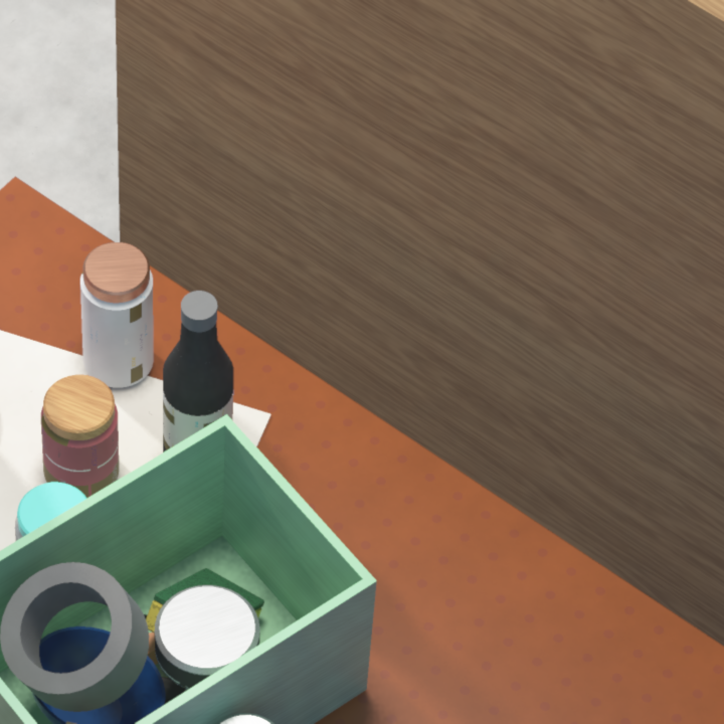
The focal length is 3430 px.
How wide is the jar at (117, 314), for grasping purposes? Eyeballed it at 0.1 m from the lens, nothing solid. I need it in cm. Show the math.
Depth ≈ 296.5 cm
Edges: (82, 315), (152, 314)
Size in the image = √((152 − 82)² + (315 − 314)²) = 70 px
Actual size = depth × size in the image / focal length = 296.5 × 70 / 3430 = 6.1 cm
